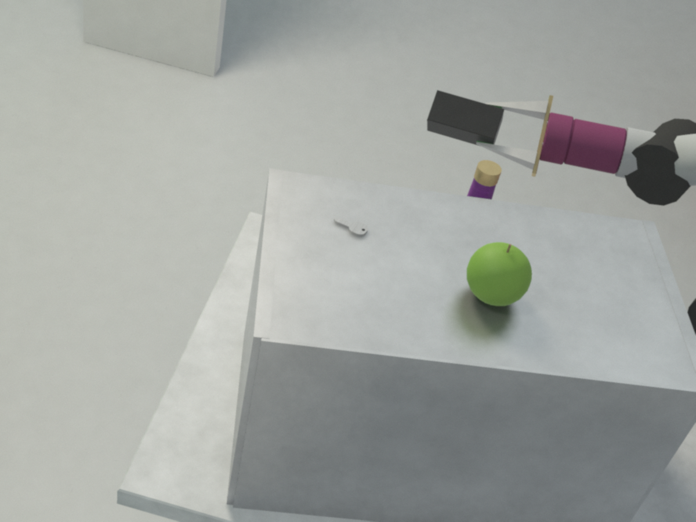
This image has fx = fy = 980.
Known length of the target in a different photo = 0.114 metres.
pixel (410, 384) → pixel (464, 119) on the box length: 0.594 metres
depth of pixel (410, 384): 0.979 metres
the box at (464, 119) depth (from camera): 1.457 metres
